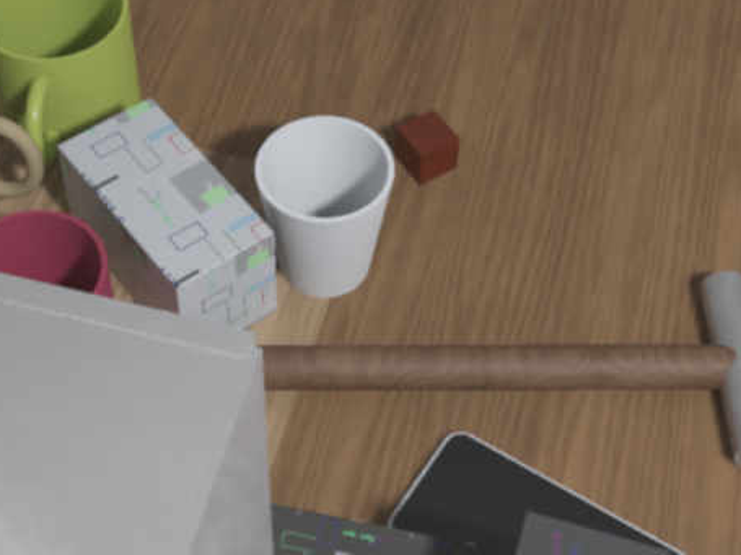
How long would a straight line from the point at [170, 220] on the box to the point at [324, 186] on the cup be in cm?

10.9 cm

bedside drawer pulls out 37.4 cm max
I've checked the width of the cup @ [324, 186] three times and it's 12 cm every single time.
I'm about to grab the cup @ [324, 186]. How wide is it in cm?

12 cm

